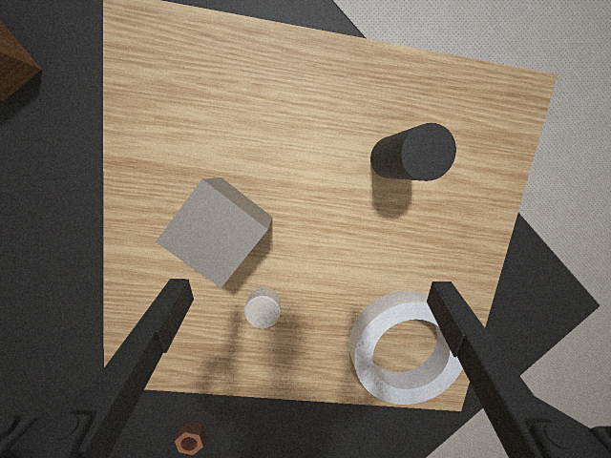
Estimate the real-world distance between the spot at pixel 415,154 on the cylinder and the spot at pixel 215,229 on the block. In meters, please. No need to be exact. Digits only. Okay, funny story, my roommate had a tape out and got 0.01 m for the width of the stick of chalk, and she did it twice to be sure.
0.15

